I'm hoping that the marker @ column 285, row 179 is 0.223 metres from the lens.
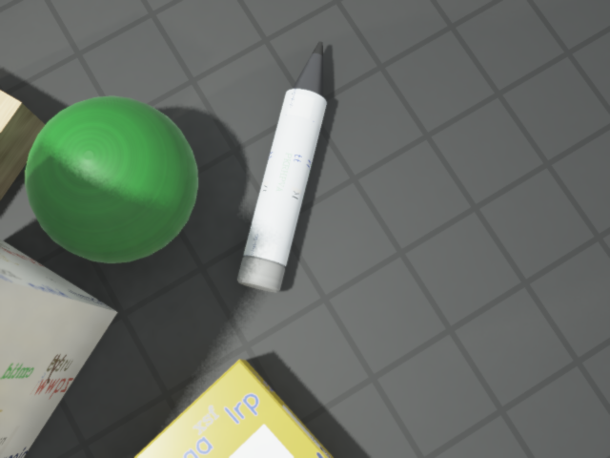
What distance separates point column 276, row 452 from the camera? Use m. 0.261
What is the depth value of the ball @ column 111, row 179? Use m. 0.243
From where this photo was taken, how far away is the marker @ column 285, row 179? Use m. 0.291
